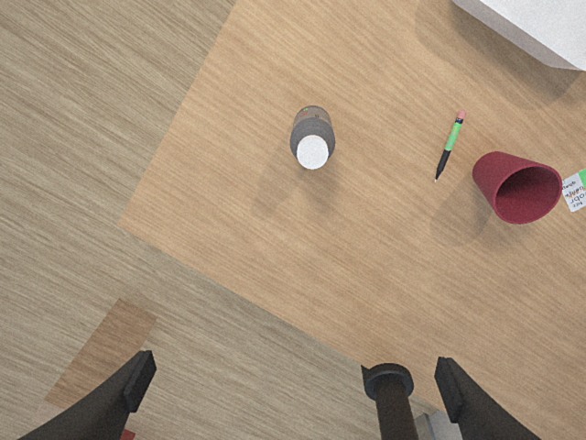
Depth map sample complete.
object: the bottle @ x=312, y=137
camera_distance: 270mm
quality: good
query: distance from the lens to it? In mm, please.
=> 270
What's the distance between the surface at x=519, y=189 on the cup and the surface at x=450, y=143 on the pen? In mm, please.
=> 84
